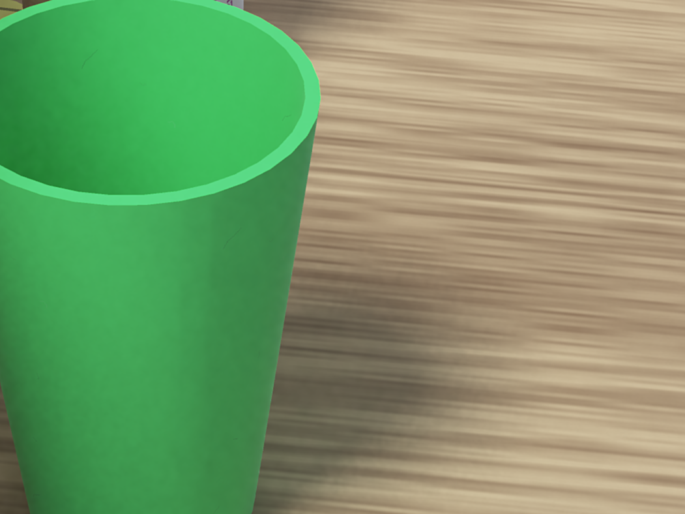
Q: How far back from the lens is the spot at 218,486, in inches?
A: 16.7 inches
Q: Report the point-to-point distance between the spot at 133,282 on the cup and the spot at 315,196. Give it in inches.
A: 7.1 inches
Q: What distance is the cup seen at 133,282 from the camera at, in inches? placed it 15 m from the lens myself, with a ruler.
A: That 15 m doesn't fit this picture. I'd estimate 14.6 inches.
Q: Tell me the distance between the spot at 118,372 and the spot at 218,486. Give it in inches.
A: 1.9 inches
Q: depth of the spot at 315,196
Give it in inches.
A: 21.5 inches
